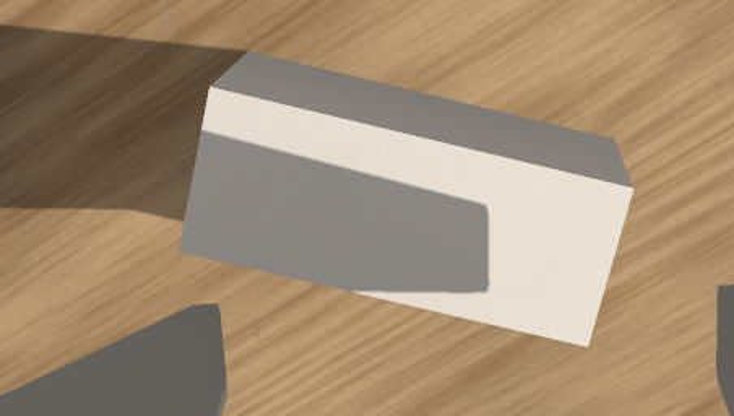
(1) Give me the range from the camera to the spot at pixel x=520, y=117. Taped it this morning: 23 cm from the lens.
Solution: 23 cm, as you mentioned.
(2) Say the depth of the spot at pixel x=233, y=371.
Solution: 25.2 cm.
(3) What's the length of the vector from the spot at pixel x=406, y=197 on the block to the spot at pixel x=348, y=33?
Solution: I get 4.2 cm.
